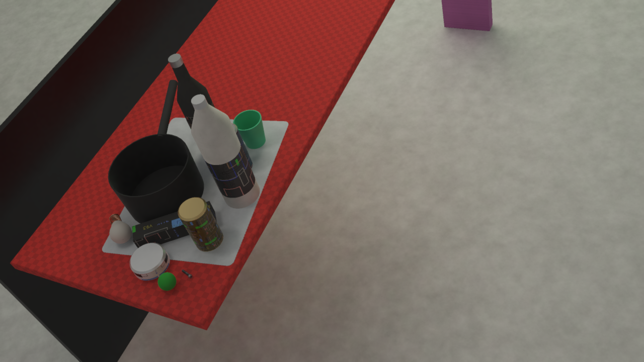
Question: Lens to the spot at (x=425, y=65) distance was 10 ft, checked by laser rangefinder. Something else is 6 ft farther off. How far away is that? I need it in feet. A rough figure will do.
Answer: 16 ft

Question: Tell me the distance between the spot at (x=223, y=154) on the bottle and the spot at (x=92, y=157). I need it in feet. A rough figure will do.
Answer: 2 ft

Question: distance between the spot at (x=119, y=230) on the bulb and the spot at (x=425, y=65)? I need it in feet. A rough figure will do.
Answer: 6 ft

